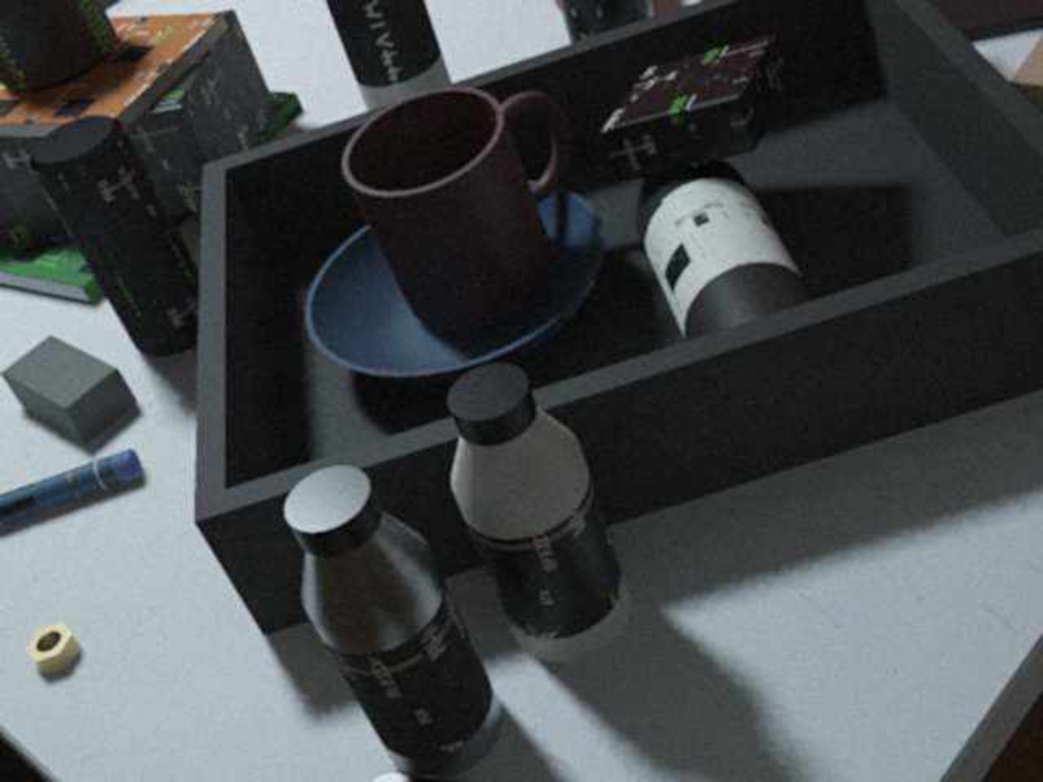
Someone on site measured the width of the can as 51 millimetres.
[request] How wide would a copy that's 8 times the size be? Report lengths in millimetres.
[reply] 408 millimetres
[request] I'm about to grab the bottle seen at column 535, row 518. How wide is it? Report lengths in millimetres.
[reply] 48 millimetres
